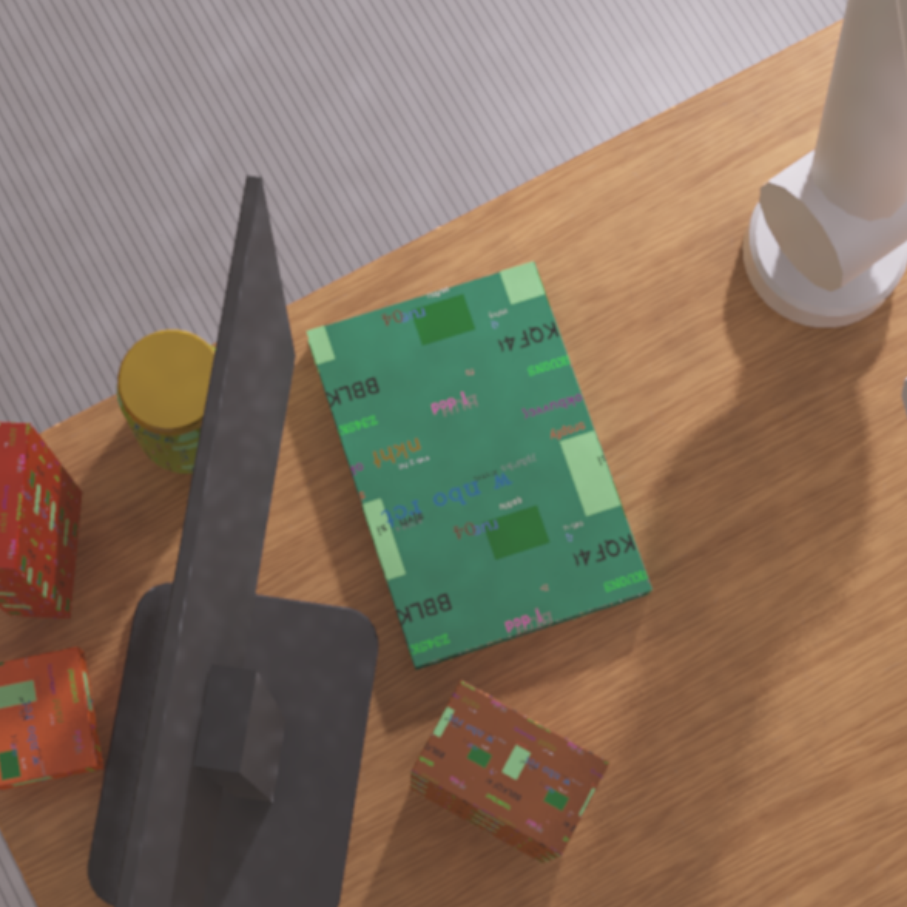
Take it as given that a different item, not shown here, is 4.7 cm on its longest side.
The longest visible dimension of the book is 25 cm.
